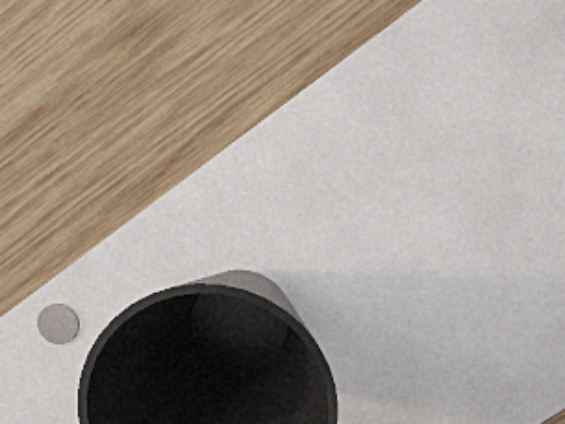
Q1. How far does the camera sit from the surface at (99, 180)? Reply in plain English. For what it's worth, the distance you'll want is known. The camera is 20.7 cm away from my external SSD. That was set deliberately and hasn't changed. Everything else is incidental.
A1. It's about 22.9 cm away.

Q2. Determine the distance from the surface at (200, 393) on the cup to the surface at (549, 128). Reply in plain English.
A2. It's about 22 cm.

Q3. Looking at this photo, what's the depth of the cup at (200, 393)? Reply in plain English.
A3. Estimated at 19.7 cm.

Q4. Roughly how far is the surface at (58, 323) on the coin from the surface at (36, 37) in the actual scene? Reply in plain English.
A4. roughly 15 cm

